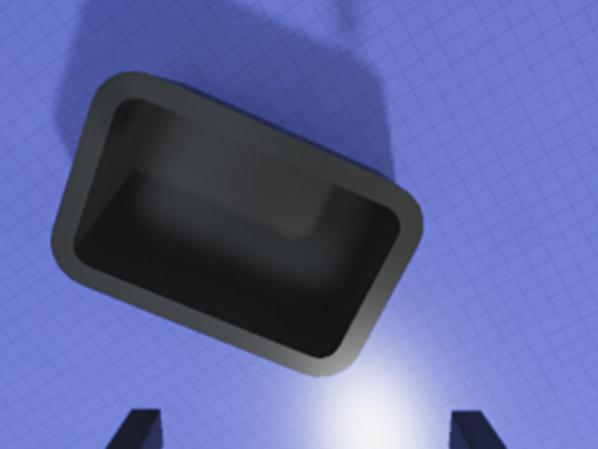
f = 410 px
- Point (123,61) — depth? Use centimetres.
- 15.9cm
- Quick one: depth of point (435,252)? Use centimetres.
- 17.9cm
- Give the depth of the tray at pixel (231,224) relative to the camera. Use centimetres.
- 17.3cm
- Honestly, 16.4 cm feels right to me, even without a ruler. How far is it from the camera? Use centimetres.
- 17.3cm
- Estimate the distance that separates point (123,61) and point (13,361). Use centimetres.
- 15cm
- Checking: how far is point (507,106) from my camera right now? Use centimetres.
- 16.3cm
